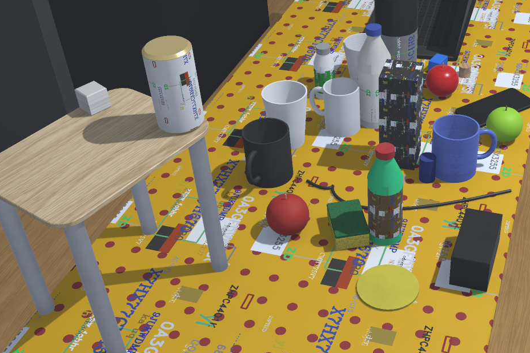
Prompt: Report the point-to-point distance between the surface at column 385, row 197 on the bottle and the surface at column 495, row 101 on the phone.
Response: About 50.2 centimetres.

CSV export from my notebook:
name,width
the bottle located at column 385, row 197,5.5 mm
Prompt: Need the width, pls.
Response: I think there's been a mix-up: it looks like 5.5 centimetres, not 5.5 mm.

